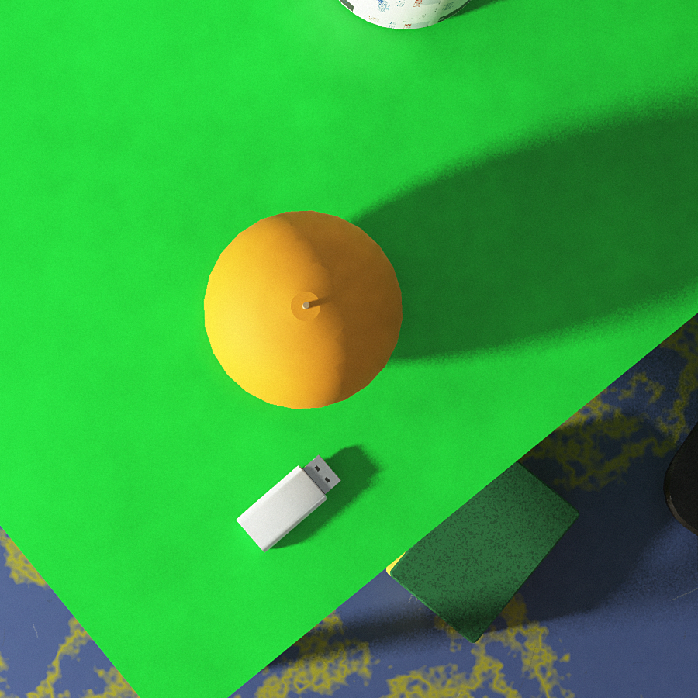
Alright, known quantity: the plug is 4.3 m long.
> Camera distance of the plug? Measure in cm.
103.9cm.
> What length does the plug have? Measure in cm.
I think there's been a mix-up: it looks like 4.3cm, not 4.3 m.
